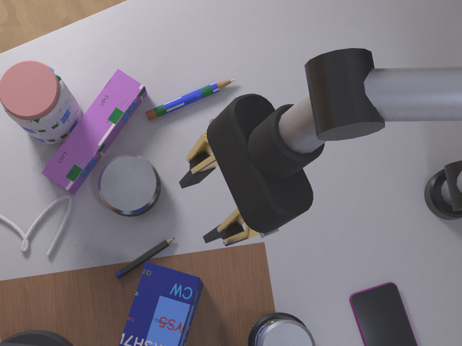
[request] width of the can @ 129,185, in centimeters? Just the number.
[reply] 8.3
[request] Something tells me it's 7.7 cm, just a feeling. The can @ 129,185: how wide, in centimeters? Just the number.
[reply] 8.3
